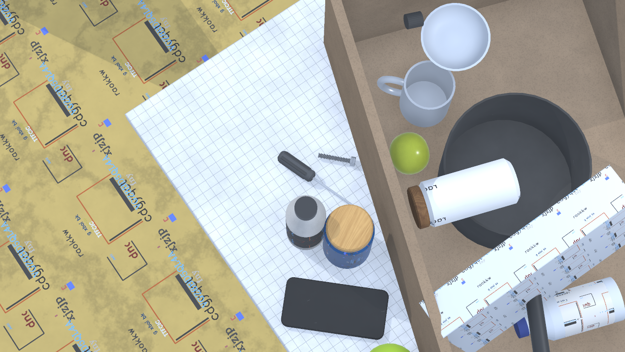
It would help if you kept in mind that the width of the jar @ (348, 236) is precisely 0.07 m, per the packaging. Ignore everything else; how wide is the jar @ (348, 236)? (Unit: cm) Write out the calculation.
Physical size ≈ 7.0 cm (your figure)
So the width is 7.0 cm.
